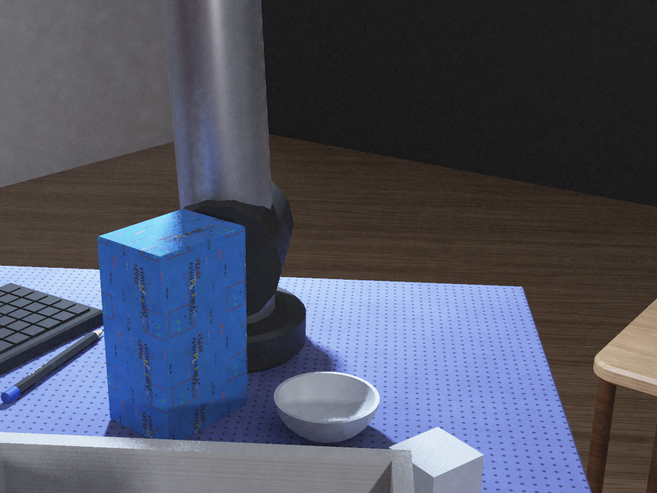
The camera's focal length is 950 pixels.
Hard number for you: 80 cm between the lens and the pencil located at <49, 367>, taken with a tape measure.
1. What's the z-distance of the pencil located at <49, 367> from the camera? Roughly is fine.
80 cm
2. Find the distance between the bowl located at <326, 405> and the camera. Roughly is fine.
around 75 cm
